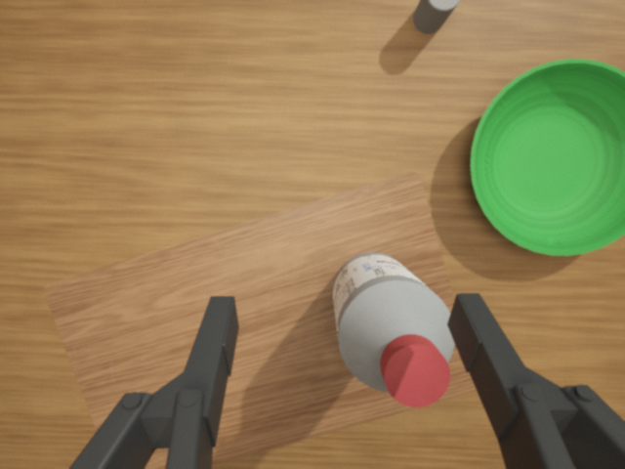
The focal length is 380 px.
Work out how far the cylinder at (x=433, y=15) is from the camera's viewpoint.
~27.6 centimetres
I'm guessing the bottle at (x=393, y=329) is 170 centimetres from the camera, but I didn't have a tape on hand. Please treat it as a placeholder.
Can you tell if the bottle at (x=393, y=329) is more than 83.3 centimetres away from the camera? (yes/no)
no
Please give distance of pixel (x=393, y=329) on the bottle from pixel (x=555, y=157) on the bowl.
~22.5 centimetres
